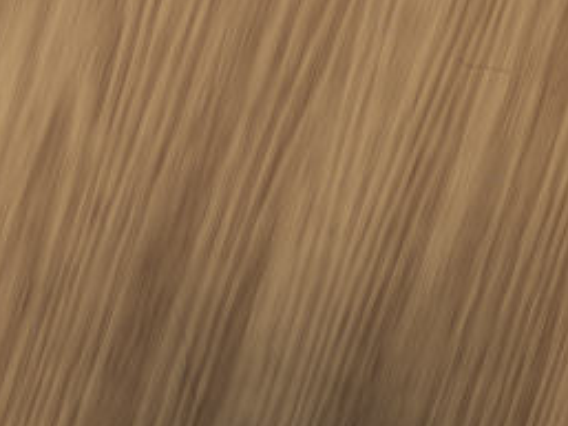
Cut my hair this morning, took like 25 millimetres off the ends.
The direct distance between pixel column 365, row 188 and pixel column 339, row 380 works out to 49 millimetres.
